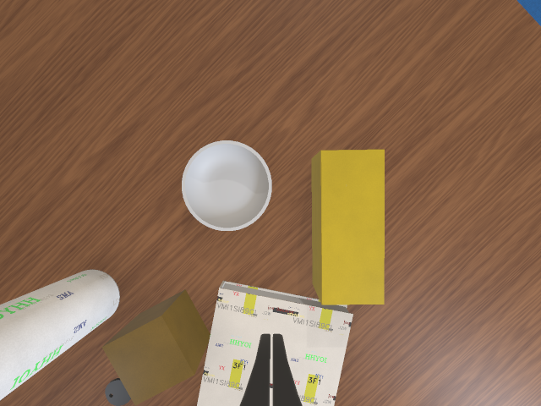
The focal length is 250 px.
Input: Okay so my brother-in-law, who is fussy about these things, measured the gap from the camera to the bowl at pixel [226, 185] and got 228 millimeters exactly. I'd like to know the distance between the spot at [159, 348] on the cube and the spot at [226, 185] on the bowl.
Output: 138 millimeters.
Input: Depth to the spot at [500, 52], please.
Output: 225 millimeters.
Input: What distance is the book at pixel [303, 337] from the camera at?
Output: 218 millimeters.
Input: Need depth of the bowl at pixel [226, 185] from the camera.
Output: 228 millimeters.
